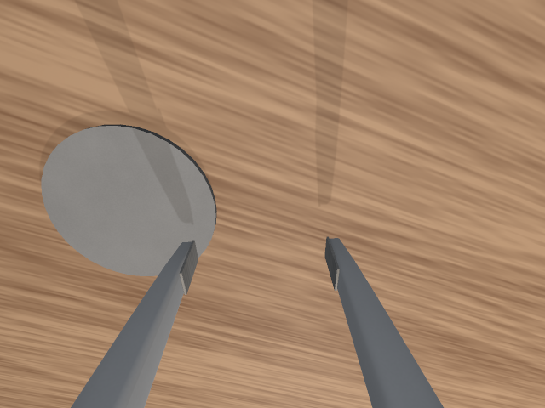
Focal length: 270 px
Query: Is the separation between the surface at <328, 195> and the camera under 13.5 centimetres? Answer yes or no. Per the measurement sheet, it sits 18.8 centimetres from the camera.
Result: no
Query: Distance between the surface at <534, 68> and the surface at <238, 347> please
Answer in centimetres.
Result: 29.5 centimetres
